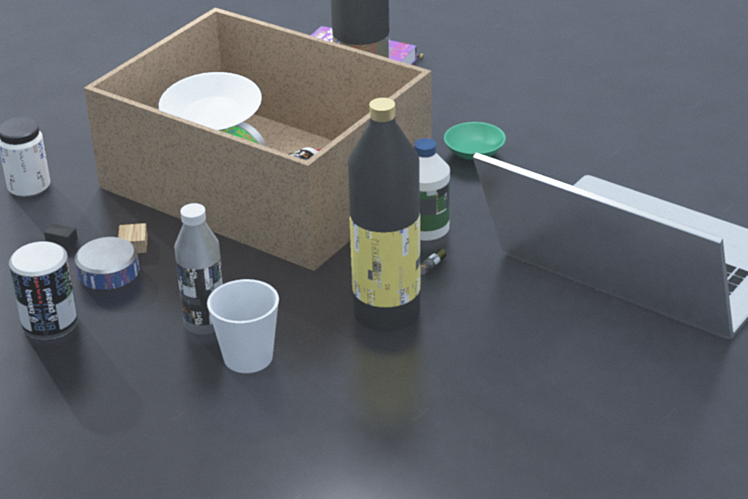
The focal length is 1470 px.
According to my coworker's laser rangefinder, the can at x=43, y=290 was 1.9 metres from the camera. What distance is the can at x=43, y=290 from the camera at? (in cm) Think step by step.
Distance = 190.0 cm, as given
There's nothing to calculate: the depth is 190.0 cm.
